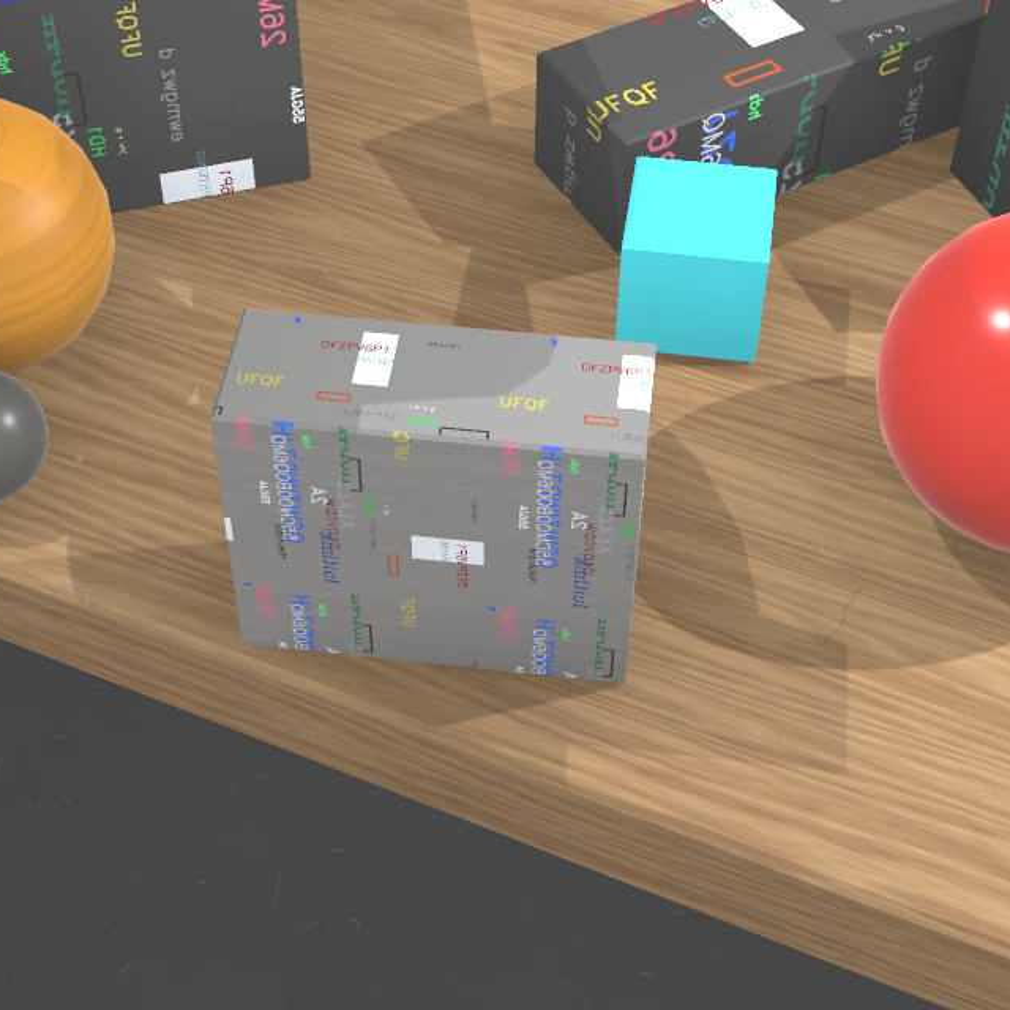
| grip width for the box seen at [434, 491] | 3.3 inches |
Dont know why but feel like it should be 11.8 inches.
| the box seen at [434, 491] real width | 3.3 inches |
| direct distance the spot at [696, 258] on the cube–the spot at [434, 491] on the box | 4.5 inches |
